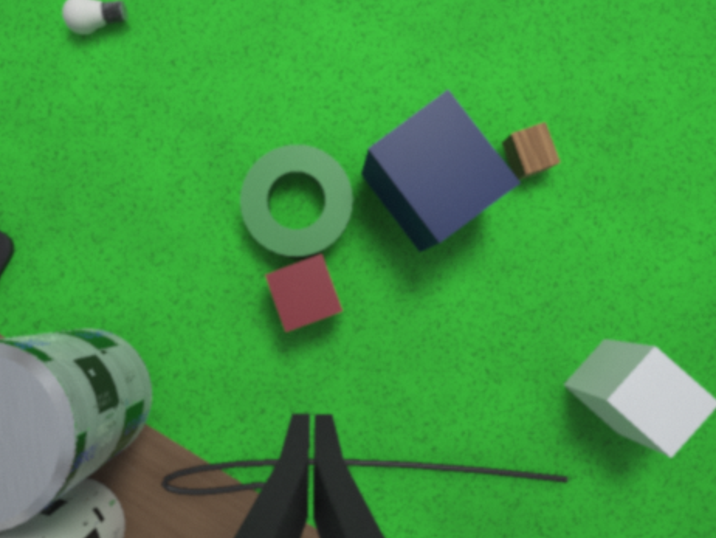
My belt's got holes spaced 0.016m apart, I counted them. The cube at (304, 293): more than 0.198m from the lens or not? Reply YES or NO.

YES

